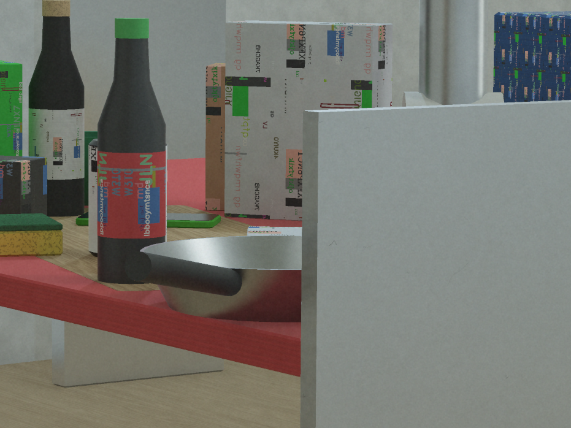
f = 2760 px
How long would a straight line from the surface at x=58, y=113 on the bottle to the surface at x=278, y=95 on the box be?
approx 0.24 metres
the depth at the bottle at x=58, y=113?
2.95 metres from the camera.
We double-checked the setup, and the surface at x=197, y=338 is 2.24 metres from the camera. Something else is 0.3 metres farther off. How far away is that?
That comes to 2.54 metres.
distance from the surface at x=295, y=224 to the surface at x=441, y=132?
I get 0.8 metres.
